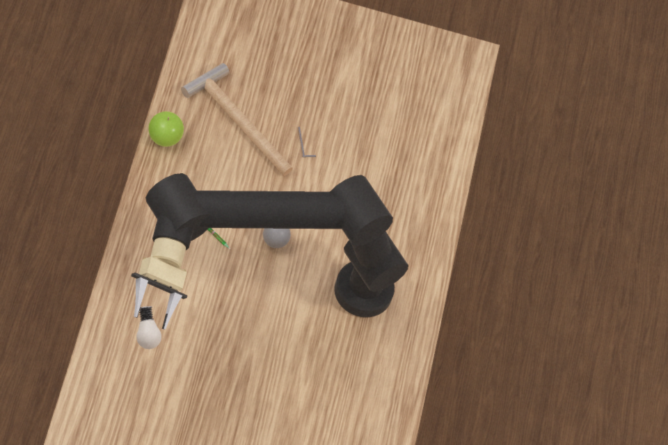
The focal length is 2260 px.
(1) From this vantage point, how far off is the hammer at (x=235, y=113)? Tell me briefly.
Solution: The distance from the camera to the hammer at (x=235, y=113) is 16 ft.
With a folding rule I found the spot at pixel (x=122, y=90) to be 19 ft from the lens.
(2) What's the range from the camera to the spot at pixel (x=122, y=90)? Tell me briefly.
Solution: Relative to the camera, the spot at pixel (x=122, y=90) sits at a depth of 19 ft.
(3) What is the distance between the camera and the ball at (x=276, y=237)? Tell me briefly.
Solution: The camera is separated from the ball at (x=276, y=237) by 15 ft.
